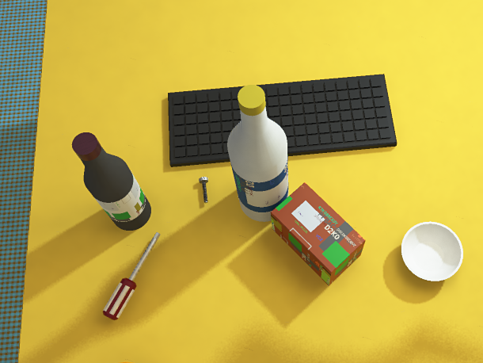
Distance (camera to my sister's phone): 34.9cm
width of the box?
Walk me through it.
Depth ~ 88.7 cm
Edge pixels: (296, 253), (336, 213)
Span in pixels = sqrt((336 - 296)**2 + (253 - 213)**2) = 57 px
Focal length ~ 630 px
Physical span = depth * span in pixels / focal length = 88.7 * 57 / 630 = 8.0 cm
